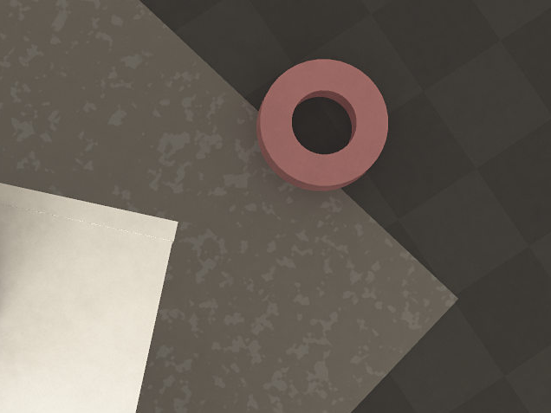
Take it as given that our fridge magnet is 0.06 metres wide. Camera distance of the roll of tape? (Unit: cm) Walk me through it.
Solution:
Real span ≈ 6.2 cm
Opposite edges: (268, 92), (377, 158)
Span in the image = √((377 - 268)² + (158 - 92)²) = 127 px
Focal length ≈ 3220 px
Depth = focal length · real span / span in the image = 3220 · 6.2 / 127 = 157.2 cm
